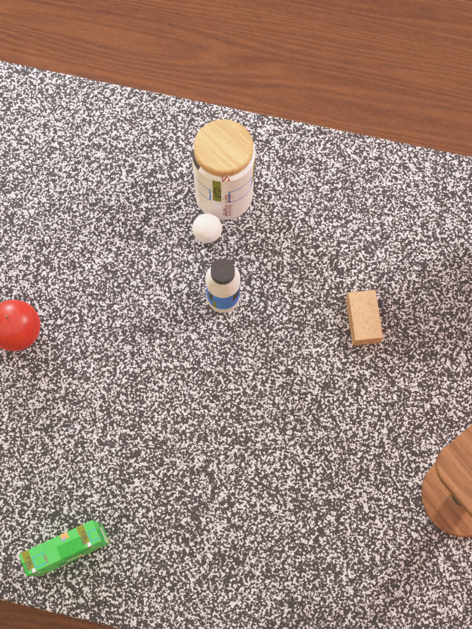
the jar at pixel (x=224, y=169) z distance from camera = 99.6 centimetres
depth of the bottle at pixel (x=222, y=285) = 100.8 centimetres
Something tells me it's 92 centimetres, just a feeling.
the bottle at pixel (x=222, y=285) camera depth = 100.8 centimetres
